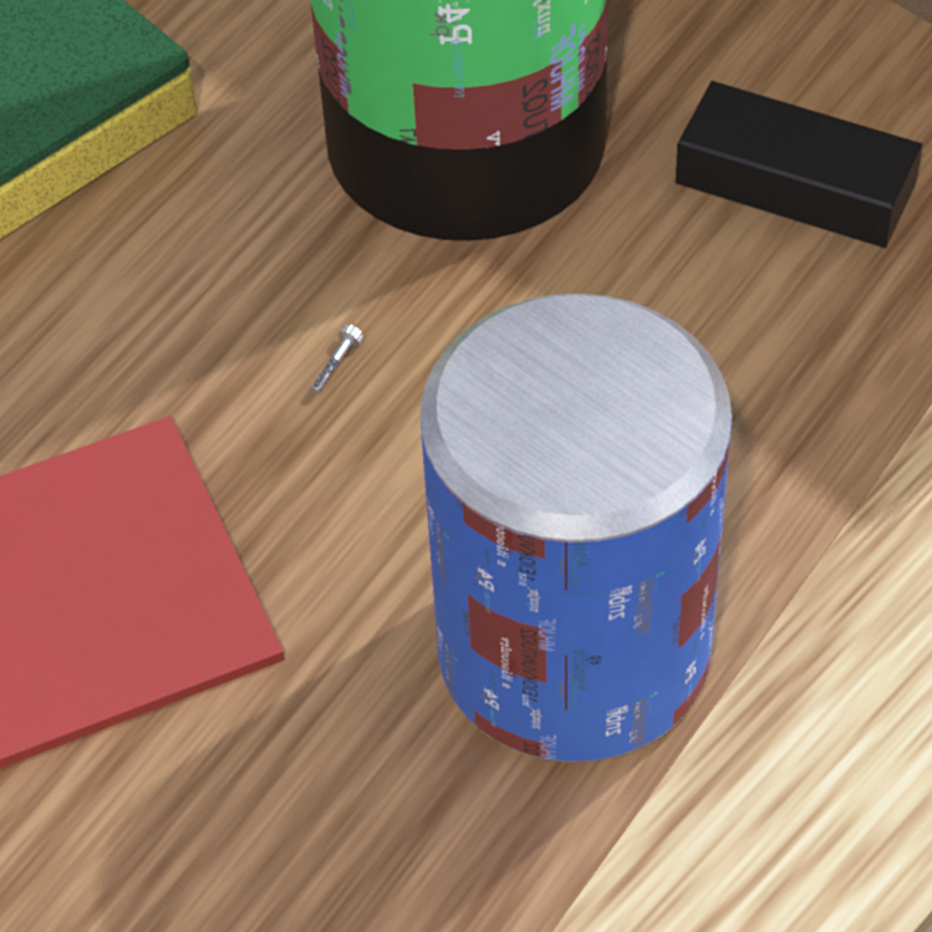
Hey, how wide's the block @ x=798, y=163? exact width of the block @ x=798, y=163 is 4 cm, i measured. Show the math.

Real span = 4.0 cm (your figure)
So the width is 4.0 cm.
